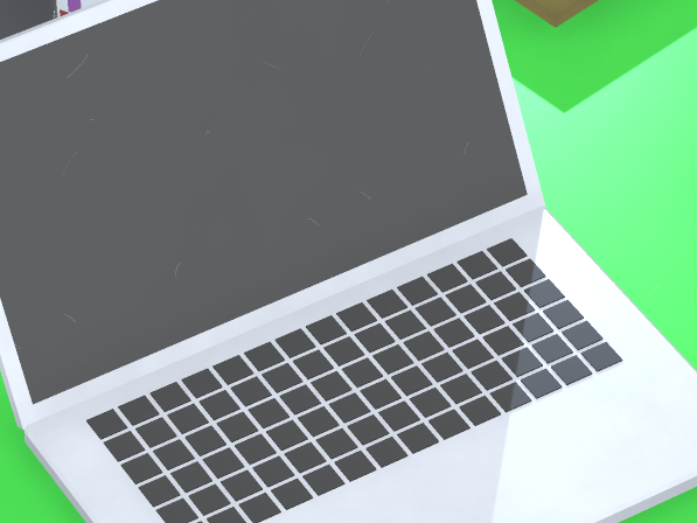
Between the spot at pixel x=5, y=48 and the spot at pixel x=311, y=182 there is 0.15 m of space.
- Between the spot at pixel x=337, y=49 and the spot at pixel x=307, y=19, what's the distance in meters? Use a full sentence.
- The Euclidean distance from the spot at pixel x=337, y=49 to the spot at pixel x=307, y=19 measures 0.02 m.
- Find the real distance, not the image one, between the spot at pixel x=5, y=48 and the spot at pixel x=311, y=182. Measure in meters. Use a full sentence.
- The Euclidean distance from the spot at pixel x=5, y=48 to the spot at pixel x=311, y=182 measures 0.15 m.
